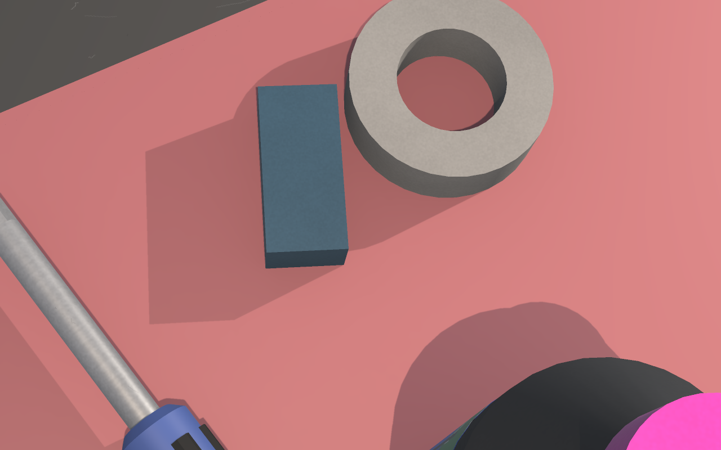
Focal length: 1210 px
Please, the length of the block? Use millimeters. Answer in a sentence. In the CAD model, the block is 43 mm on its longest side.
The answer is 43 mm.

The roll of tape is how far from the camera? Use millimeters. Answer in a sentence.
The camera is 298 mm from the roll of tape.

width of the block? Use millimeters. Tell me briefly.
19 mm wide.

